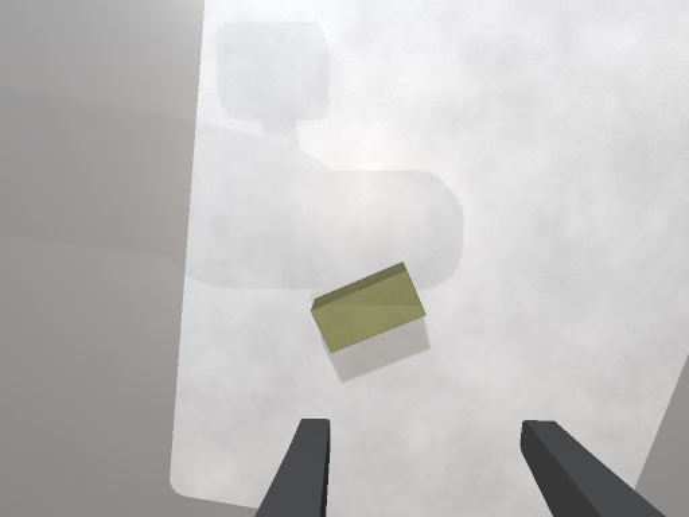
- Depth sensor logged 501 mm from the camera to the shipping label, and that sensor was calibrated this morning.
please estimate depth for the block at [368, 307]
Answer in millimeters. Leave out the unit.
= 215
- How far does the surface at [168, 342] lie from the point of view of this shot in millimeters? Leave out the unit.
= 249
